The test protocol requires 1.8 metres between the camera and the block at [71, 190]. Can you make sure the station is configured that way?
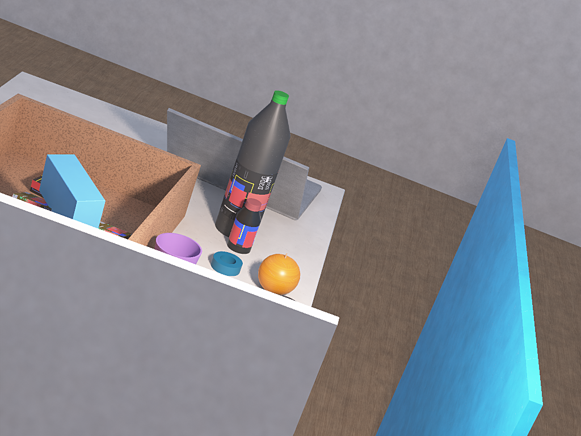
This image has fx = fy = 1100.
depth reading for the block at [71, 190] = 1.85 metres
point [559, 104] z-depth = 4.97 metres
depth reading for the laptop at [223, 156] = 2.33 metres
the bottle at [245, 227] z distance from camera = 2.17 metres
